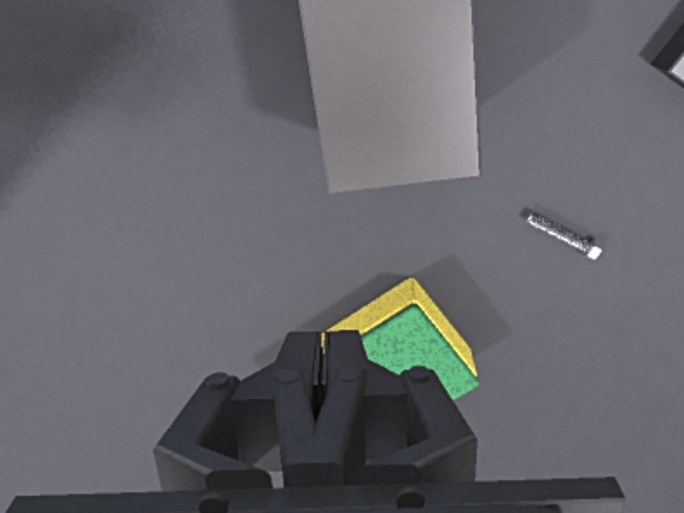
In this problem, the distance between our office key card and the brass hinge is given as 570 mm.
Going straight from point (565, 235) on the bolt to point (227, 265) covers 179 mm.
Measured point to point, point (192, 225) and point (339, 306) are 91 mm apart.
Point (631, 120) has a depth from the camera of 313 mm.
